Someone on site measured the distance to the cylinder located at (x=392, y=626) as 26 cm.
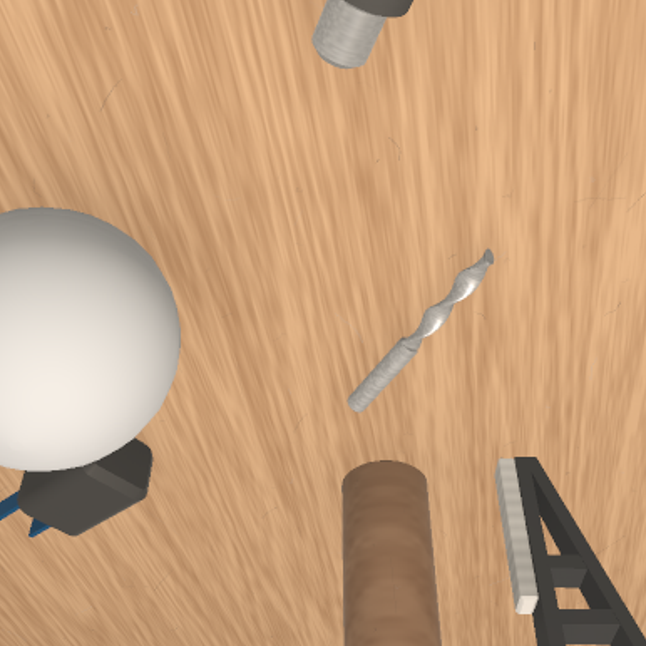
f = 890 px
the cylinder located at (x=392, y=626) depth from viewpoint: 26 cm
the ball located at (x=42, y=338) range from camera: 18.2 cm
